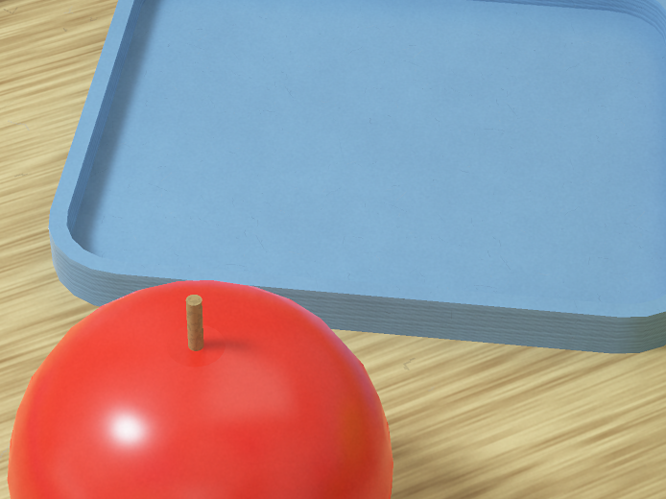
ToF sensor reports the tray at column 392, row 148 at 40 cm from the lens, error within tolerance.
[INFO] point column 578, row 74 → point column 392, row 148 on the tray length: 5 cm
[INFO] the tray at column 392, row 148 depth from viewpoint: 40 cm
